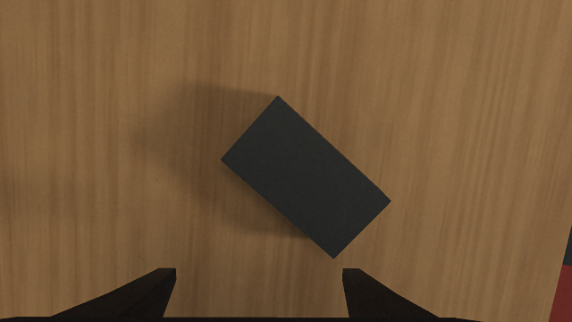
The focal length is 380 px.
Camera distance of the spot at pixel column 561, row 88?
Roughly 174 millimeters
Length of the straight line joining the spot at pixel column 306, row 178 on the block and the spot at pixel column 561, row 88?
Roughly 125 millimeters
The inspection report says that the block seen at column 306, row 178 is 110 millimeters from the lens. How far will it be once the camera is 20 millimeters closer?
90 millimeters
